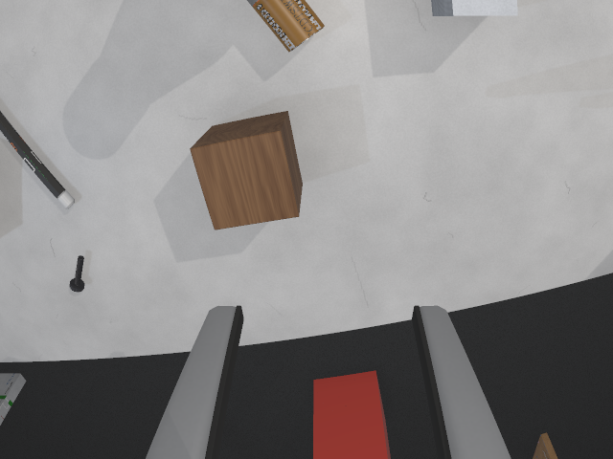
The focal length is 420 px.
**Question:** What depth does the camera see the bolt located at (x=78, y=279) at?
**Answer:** Along the camera's viewing axis, the bolt located at (x=78, y=279) is 22.3 cm out.

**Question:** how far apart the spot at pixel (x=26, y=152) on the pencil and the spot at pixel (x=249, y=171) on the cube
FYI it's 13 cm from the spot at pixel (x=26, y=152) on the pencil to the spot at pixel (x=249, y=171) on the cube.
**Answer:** Straight-line distance, the spot at pixel (x=26, y=152) on the pencil to the spot at pixel (x=249, y=171) on the cube: 13 cm.

